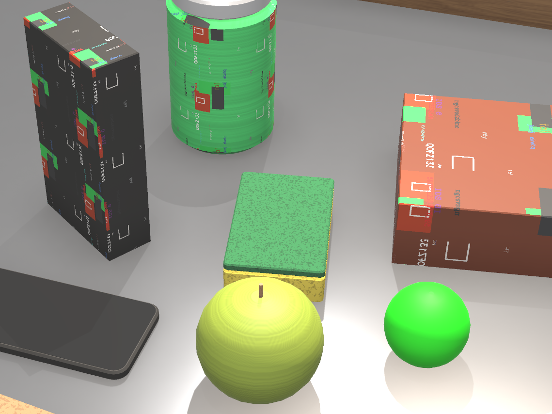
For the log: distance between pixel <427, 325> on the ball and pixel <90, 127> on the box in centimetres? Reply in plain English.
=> The 3D distance between pixel <427, 325> on the ball and pixel <90, 127> on the box comes to 26.1 centimetres.
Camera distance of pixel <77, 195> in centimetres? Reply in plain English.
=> The camera sees pixel <77, 195> at a depth of 83.8 centimetres.
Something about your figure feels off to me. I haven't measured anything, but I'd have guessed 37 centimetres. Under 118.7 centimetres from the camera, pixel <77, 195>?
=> Yes
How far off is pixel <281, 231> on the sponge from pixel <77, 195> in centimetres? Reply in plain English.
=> Going straight from pixel <281, 231> on the sponge to pixel <77, 195> covers 15.2 centimetres.
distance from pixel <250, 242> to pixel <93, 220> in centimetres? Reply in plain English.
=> Between pixel <250, 242> and pixel <93, 220>, the distance is 11.7 centimetres.
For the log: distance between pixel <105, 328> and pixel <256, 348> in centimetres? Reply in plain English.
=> The segment joining pixel <105, 328> and pixel <256, 348> has a length of 13.5 centimetres.
